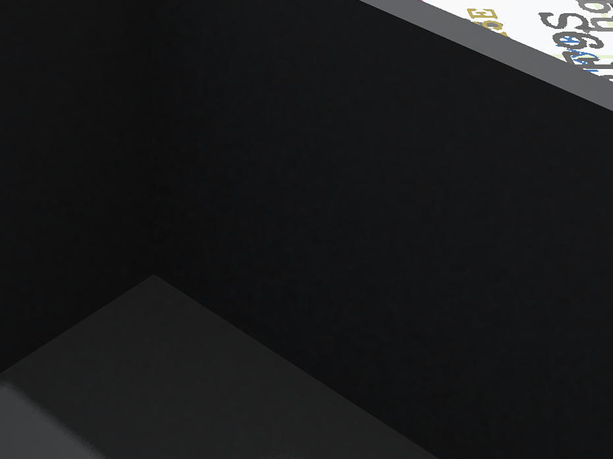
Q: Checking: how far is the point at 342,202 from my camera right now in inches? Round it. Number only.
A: 10
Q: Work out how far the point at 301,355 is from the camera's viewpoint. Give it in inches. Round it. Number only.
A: 12
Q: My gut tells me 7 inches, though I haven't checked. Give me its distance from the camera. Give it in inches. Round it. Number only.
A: 12
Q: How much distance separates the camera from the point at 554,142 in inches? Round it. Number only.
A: 8
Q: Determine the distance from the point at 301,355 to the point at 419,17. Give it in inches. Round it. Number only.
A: 4
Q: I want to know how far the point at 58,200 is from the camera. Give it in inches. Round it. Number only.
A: 11
